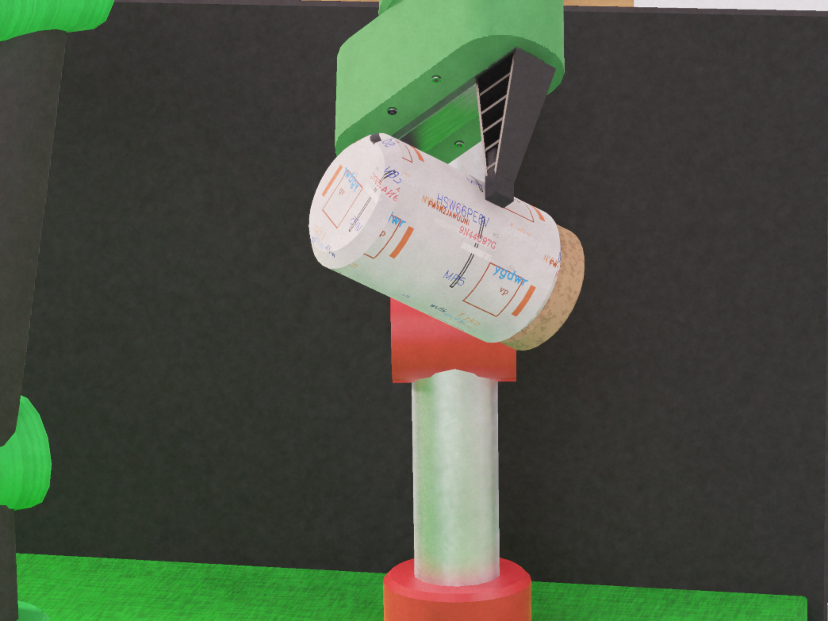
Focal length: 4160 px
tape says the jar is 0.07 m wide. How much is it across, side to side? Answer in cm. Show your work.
True size = 7.0 cm (from the question)
There's nothing to calculate: the width is 7.0 cm.
